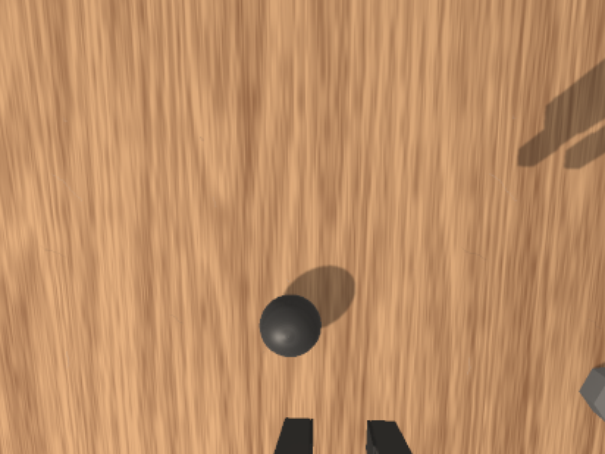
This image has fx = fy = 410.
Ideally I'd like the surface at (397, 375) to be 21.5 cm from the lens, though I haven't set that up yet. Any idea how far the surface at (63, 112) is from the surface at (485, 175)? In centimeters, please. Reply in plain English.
Straight line: 27.4 cm.
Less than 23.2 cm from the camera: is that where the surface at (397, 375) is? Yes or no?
no
